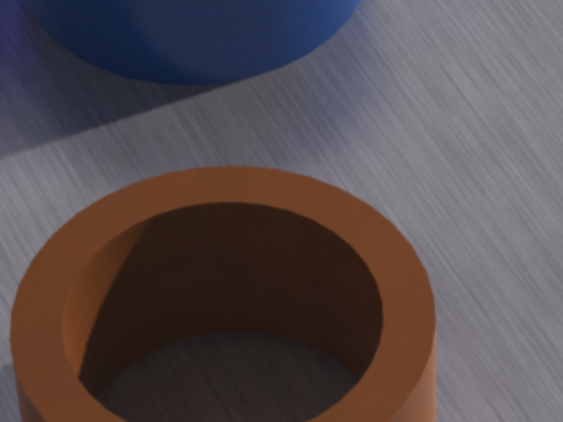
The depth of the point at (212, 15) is 0.874 m.
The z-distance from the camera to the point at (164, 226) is 0.797 m.
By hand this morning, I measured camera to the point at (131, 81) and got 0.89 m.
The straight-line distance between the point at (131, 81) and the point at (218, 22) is 0.034 m.
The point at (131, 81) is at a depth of 0.89 m.
